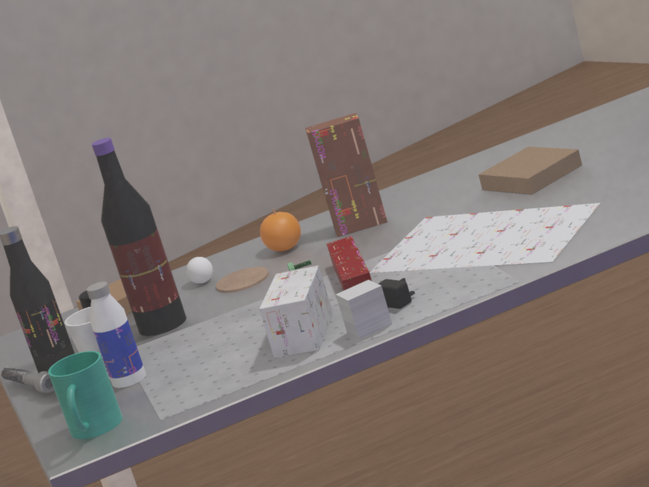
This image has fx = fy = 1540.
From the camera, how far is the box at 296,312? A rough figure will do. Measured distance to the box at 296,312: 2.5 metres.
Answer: 2.5 metres
